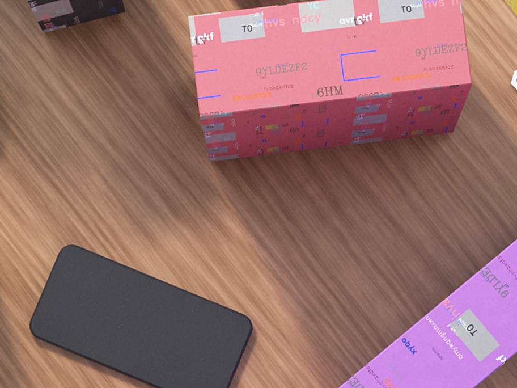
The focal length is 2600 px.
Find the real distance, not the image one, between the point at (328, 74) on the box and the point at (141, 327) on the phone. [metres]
~0.27 m
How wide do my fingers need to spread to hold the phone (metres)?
~0.07 m
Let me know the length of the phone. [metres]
~0.15 m
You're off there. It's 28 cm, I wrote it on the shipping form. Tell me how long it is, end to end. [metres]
0.28 m
